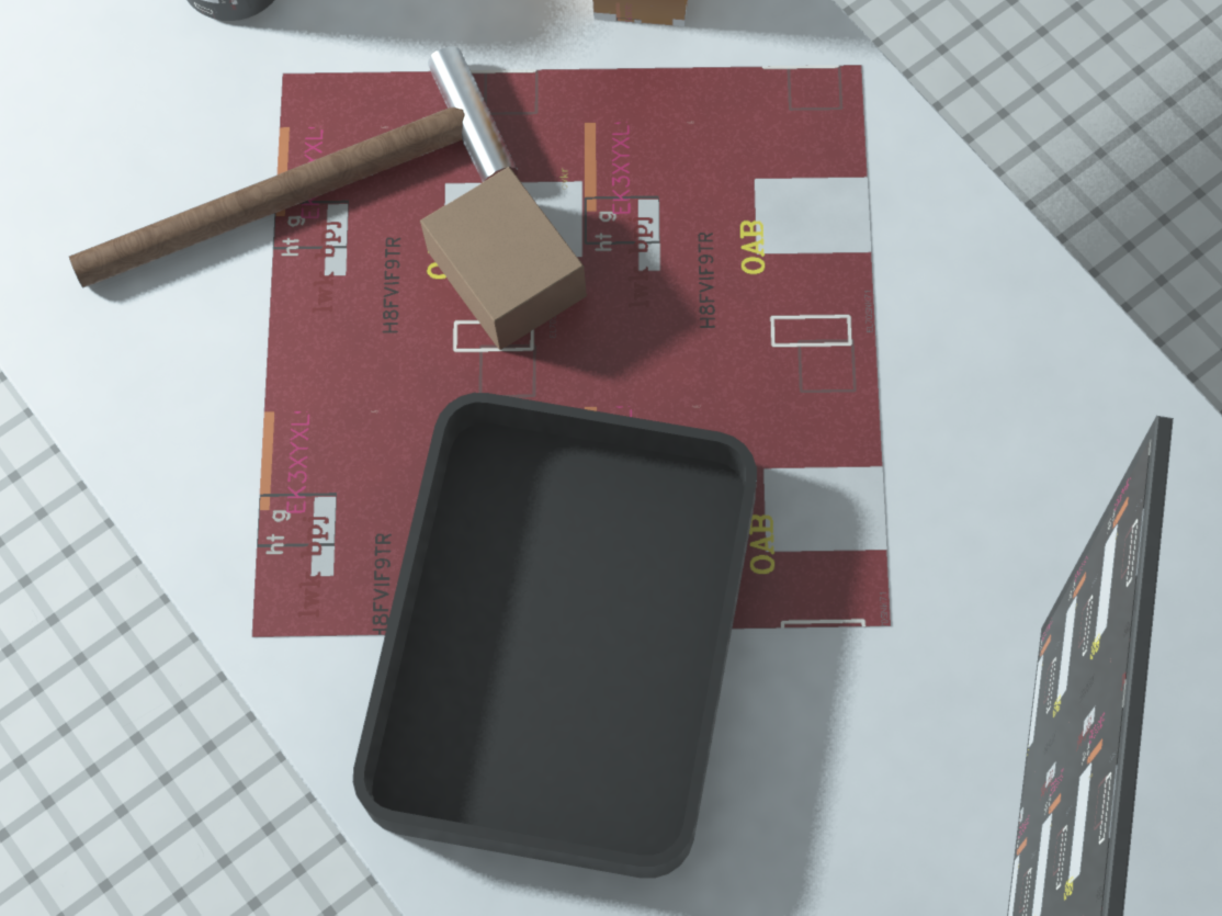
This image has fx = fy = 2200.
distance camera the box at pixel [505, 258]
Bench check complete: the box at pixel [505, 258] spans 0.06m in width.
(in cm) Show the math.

Real size ≈ 6.0 cm, as given
Opposite edges: (458, 291), (551, 223)
Size in the image = sqrt((551 - 458)^2 + (291 - 223)^2) = 115 px
Depth = focal length * real size / size in the image = 2200 * 6.0 / 115 = 114.8 cm
